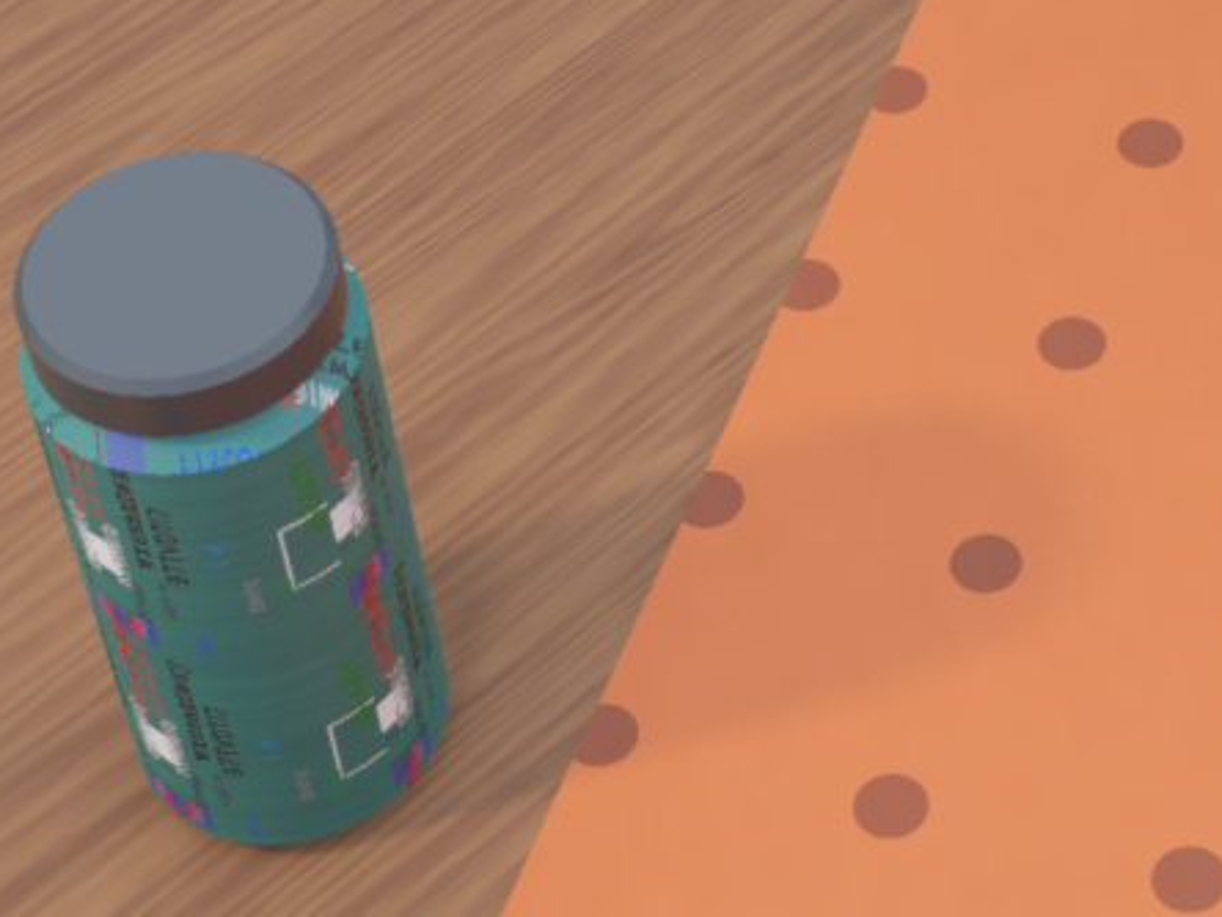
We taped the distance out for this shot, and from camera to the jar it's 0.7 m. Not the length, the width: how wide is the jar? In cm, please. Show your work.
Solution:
Distance from the camera ~ 70.0 cm (given)
Edge pixels: (72, 547), (398, 447)
Size in the image = sqrt((398 - 72)**2 + (547 - 447)**2) = 341 px
Focal length ~ 4150 px
True size = distance from the camera * size in the image / focal length = 70.0 * 341 / 4150 = 5.8 cm
